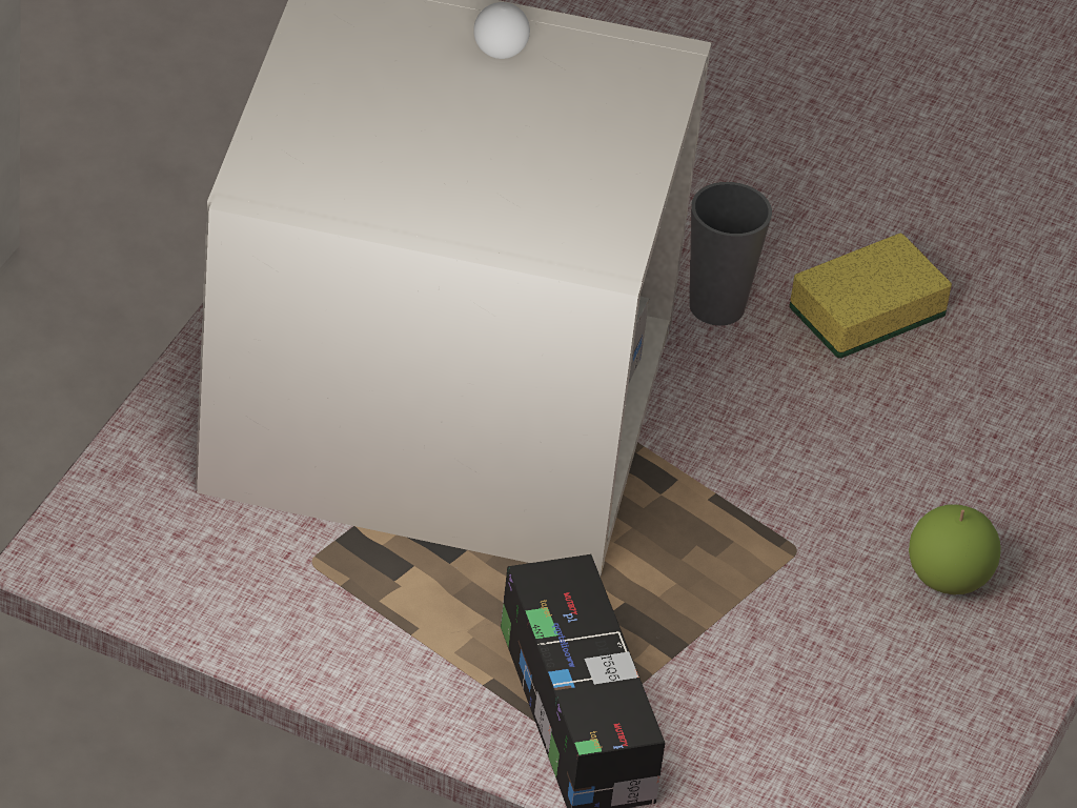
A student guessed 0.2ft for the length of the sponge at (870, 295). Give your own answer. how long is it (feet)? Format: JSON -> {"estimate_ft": 0.4}
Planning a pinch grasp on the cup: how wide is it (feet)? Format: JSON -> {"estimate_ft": 0.2}
